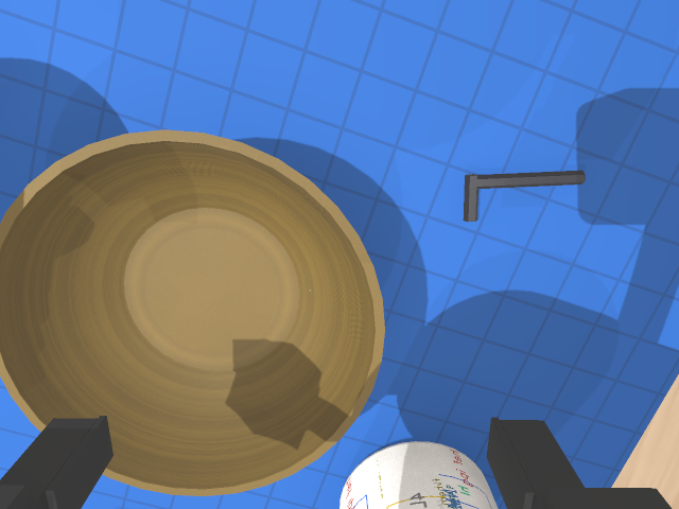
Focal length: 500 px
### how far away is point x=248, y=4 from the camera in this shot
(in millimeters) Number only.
164

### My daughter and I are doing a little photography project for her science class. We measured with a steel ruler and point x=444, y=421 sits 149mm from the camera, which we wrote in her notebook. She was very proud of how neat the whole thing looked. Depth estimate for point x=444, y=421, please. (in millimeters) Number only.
149

